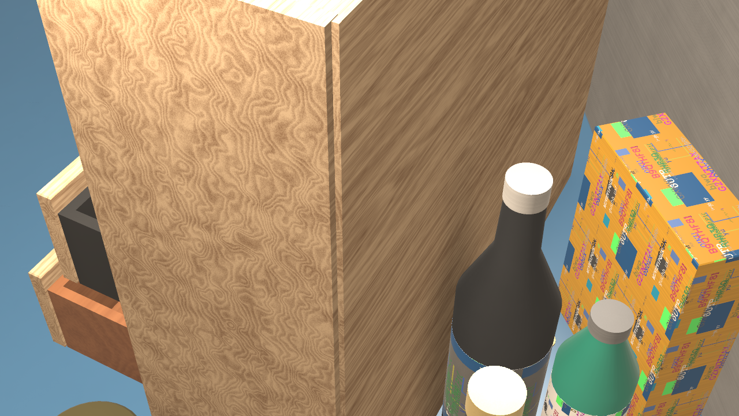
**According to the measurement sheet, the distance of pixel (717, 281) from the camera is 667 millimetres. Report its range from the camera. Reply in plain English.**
667 millimetres.

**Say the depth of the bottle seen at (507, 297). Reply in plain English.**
It's 633 millimetres away.

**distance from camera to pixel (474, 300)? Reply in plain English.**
Depth: 649 millimetres.

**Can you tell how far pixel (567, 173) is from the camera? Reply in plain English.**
1009 millimetres.

